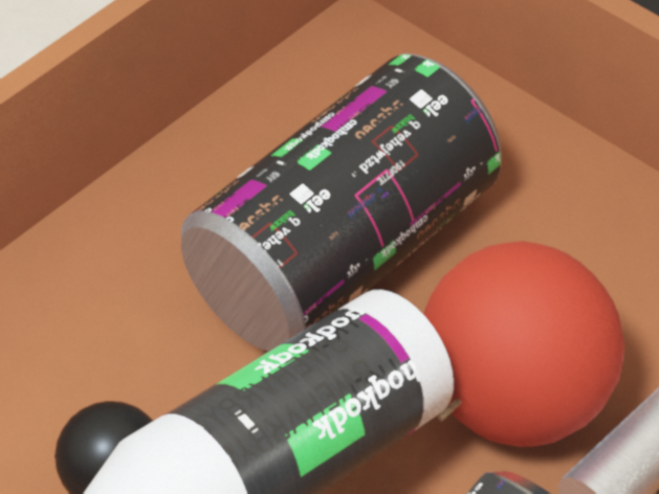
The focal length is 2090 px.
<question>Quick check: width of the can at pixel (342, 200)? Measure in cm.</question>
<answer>6.4</answer>
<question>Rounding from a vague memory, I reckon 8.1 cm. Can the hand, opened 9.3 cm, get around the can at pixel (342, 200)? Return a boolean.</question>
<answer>True</answer>
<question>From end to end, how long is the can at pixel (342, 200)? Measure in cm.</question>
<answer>13.4</answer>
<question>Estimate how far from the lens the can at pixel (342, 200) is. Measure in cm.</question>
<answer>78.7</answer>
